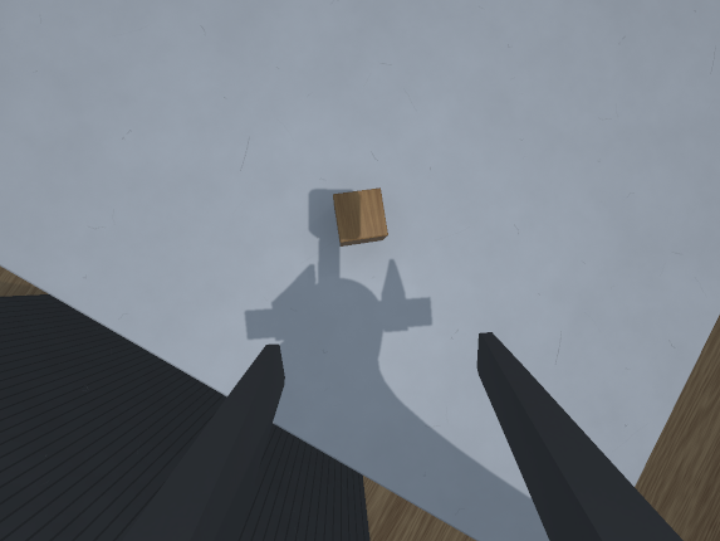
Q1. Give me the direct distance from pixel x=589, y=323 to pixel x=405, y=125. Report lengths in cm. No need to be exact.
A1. The vector from pixel x=589, y=323 to pixel x=405, y=125 has a length of 26 cm.

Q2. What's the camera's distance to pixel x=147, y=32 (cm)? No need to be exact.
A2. Pixel x=147, y=32 sits 33 cm from the camera.

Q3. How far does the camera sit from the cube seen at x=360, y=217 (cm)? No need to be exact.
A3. The distance from the camera to the cube seen at x=360, y=217 is 29 cm.

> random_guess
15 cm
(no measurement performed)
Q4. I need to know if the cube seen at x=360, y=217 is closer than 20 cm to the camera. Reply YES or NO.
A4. NO

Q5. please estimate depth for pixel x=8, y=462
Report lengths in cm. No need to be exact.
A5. Pixel x=8, y=462 sits 53 cm from the camera.

